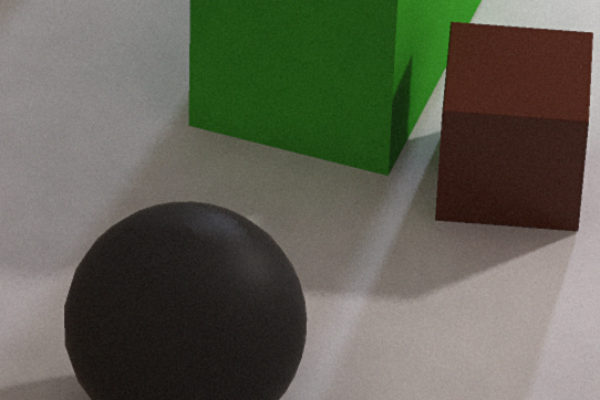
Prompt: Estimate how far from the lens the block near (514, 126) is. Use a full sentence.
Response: The block near (514, 126) is at a depth of 979 mm.

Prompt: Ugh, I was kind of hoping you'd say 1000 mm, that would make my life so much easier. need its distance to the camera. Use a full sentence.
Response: The camera sees the block near (514, 126) at a depth of 979 mm.

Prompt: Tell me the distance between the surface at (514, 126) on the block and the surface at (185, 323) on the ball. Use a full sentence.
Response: A straight line from the surface at (514, 126) on the block to the surface at (185, 323) on the ball would be 120 mm long.

